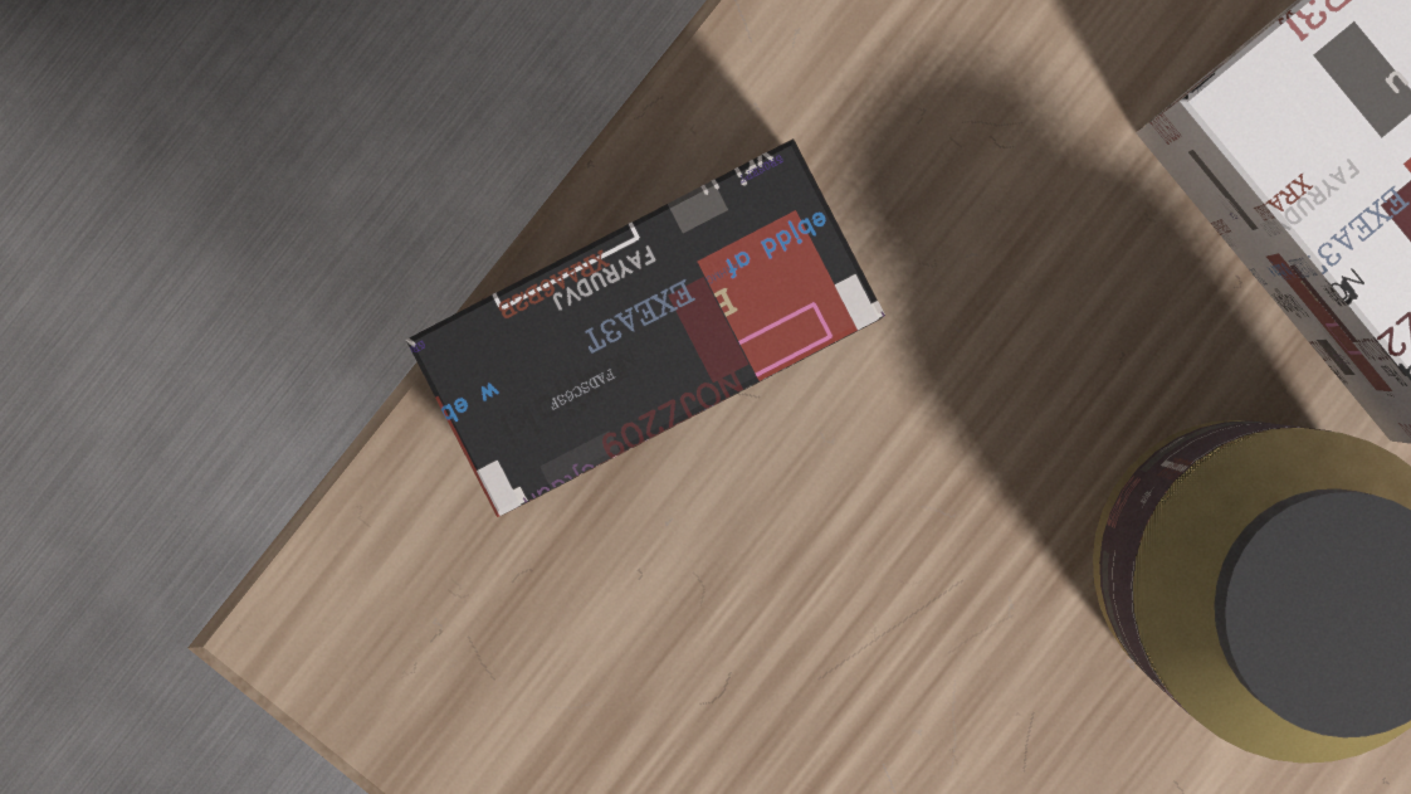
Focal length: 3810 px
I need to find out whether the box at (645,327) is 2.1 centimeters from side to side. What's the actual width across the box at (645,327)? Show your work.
Distance from the camera ~ 53.2 cm
Opposite edges: (599, 240), (692, 417)
Span in pixels = sqrt((692 - 599)**2 + (417 - 240)**2) = 200 px
Actual span = distance from the camera * span in pixels / focal length = 53.2 * 200 / 3810 = 2.8 cm
